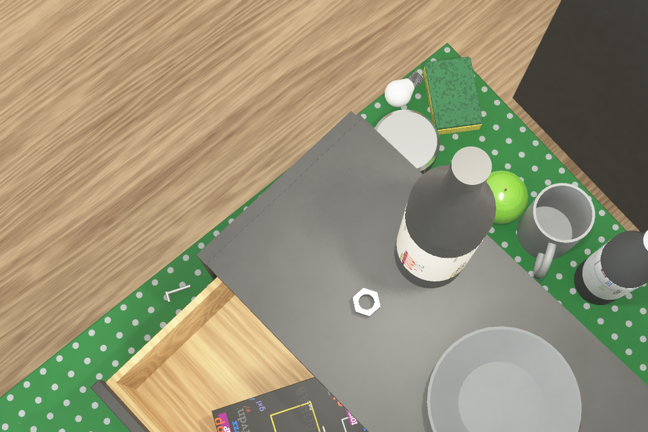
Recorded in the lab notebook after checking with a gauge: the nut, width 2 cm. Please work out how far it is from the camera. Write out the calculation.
Real size = 2.0 cm (your figure)
Endpoints: (353, 298), (379, 307)
Size in the image = sqrt((379 - 353)^2 + (307 - 298)^2) = 28 px
Focal length ≈ 910 px
Distance from the camera = focal length * real size / size in the image = 910 * 2.0 / 28 = 65.0 cm
